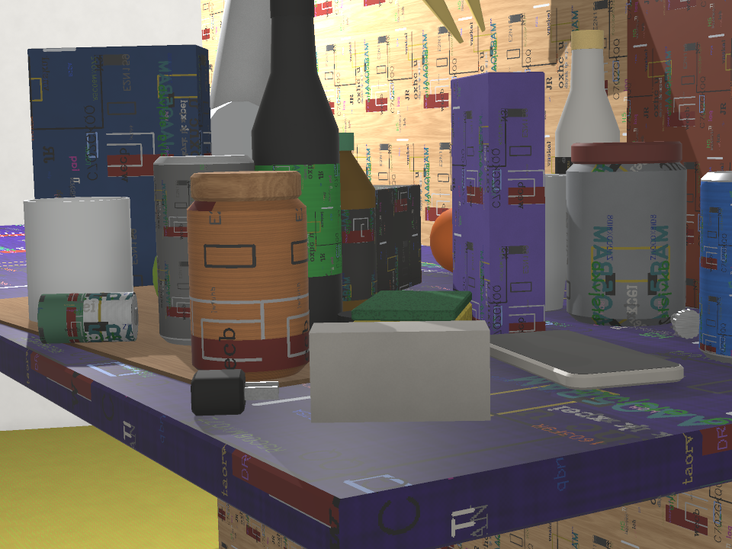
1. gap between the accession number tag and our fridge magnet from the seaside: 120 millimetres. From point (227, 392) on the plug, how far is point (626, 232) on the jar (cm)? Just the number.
36.2
